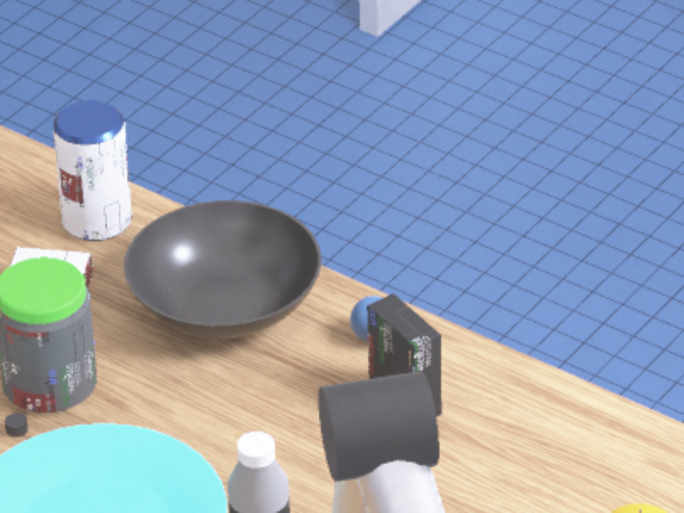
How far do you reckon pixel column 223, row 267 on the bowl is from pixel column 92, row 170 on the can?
0.15 metres
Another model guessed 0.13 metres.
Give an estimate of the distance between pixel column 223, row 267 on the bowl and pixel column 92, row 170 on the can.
0.15 metres
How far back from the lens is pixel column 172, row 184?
5.05 metres
